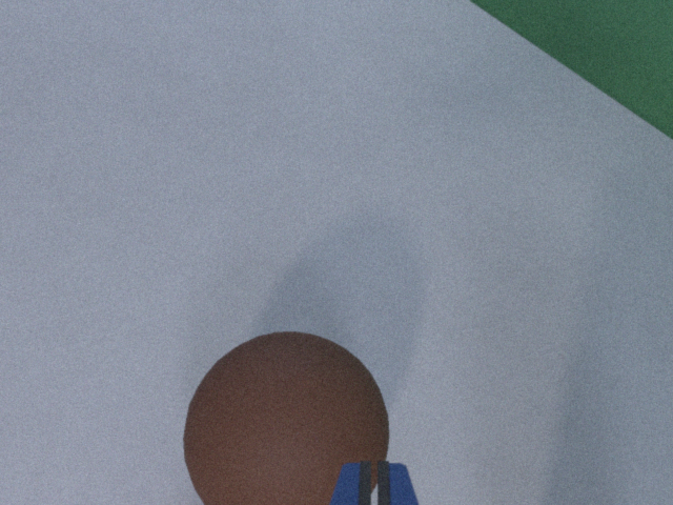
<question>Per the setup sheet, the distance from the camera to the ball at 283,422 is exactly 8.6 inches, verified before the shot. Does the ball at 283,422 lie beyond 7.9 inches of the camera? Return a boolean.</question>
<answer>true</answer>
